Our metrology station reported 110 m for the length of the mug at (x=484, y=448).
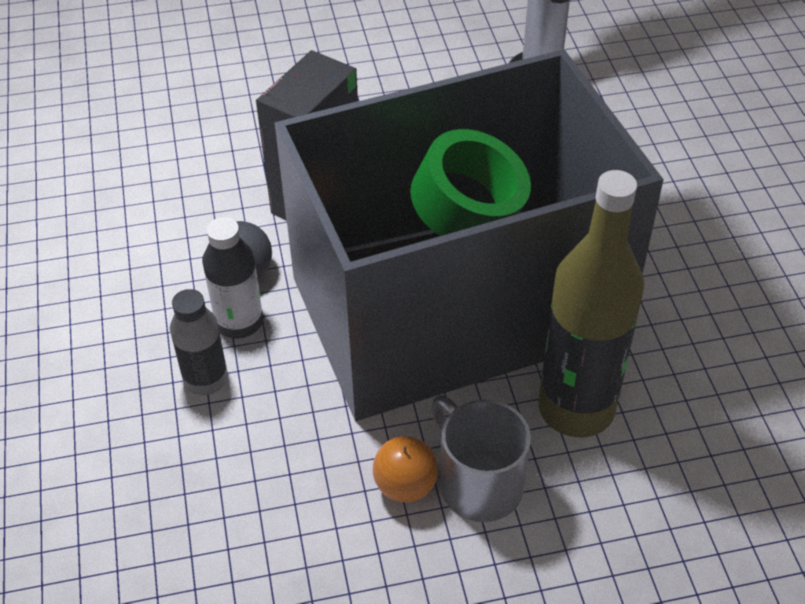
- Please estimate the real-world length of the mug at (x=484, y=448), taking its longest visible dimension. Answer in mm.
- About 111mm, going by the photo. Is 110 m a typo?
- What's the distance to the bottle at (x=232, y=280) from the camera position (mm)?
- Roughly 1132mm.
